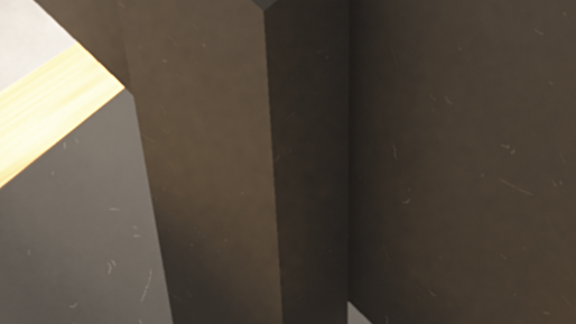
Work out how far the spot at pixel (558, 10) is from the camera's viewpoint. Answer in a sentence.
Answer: It's about 416 mm away.
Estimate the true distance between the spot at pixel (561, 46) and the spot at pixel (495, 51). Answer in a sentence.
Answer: They're about 27 mm apart.
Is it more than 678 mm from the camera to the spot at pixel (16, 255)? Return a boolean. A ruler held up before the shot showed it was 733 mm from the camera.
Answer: True.
